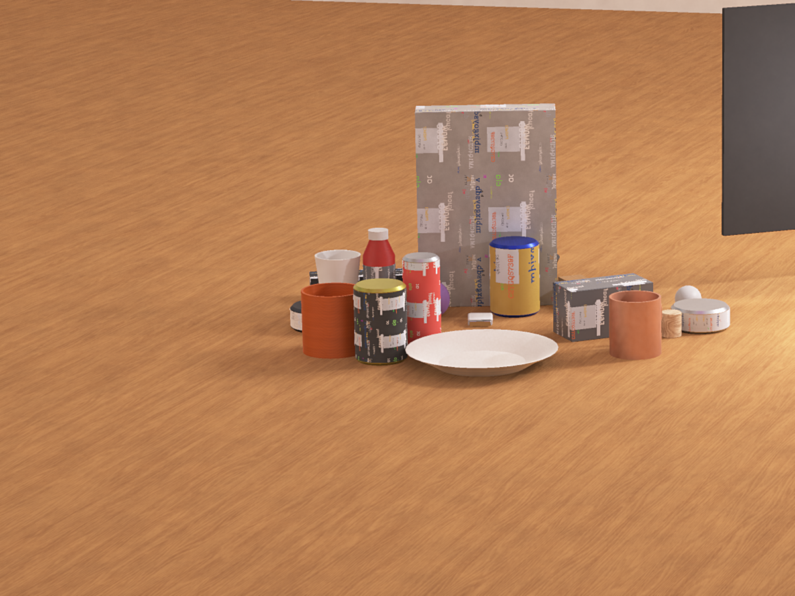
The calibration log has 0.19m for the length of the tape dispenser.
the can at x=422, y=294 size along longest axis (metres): 0.12
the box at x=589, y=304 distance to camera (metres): 3.96
